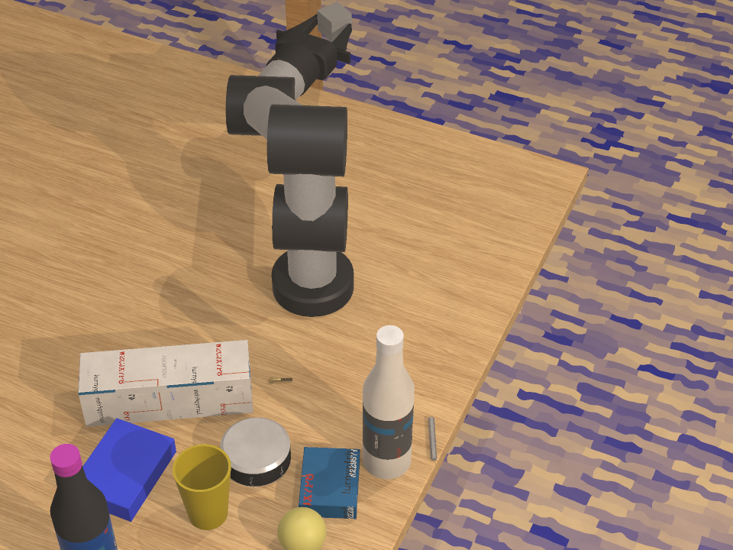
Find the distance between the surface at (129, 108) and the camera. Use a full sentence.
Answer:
The surface at (129, 108) is at a depth of 213 cm.
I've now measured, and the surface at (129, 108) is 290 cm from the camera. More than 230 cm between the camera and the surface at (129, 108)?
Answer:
Yes
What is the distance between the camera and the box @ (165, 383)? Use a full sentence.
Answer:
Measured from the camera, the box @ (165, 383) is 225 cm away.
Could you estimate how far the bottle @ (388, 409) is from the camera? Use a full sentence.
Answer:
The distance between the lens and the bottle @ (388, 409) is 210 cm.
